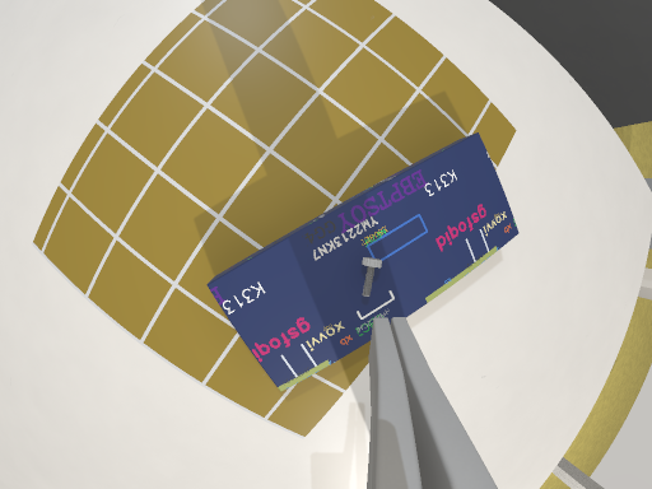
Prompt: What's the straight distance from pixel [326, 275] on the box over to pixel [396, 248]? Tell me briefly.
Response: Approximately 49 millimeters.

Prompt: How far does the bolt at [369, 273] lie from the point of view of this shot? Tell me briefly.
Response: Roughly 185 millimeters.

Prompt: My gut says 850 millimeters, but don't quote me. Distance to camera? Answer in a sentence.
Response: It's 185 millimeters away.

